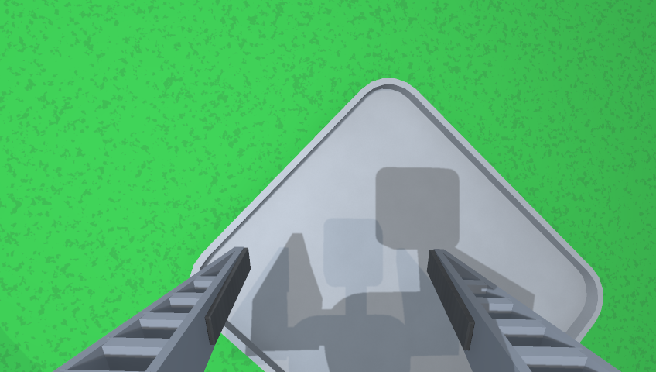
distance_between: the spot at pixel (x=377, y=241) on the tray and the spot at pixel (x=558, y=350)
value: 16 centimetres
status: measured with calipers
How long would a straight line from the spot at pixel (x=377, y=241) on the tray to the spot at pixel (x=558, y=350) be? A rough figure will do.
16 centimetres
